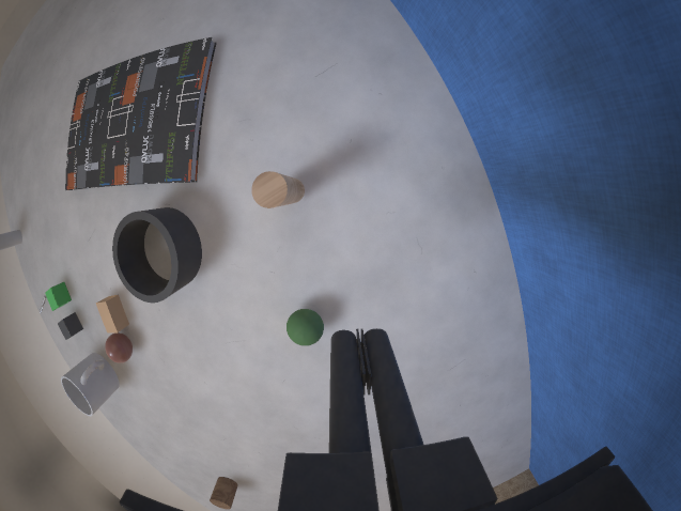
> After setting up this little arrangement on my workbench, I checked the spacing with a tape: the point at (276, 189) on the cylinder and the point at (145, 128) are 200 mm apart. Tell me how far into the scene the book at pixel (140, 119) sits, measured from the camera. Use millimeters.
approx. 212 mm
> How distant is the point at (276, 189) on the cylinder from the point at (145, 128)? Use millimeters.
200 mm
